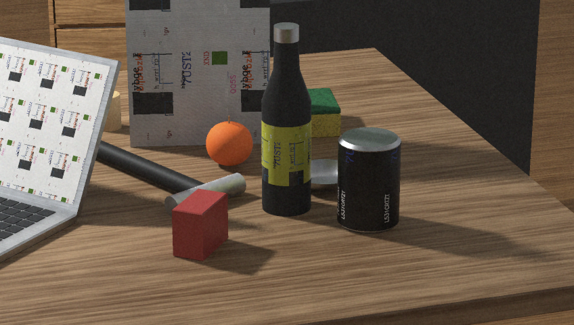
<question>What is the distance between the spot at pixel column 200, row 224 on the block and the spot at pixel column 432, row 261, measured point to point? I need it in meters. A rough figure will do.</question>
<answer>Roughly 0.3 m</answer>
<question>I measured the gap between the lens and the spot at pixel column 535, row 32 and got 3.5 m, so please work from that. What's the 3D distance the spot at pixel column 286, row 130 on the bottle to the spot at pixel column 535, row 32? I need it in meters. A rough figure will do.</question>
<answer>Roughly 1.7 m</answer>
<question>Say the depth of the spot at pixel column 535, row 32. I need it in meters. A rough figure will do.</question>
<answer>3.5 m</answer>
